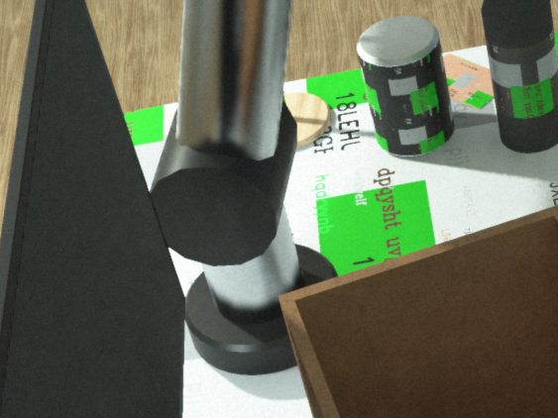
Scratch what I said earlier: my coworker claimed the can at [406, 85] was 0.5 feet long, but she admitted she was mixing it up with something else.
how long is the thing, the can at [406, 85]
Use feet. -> 0.4 feet
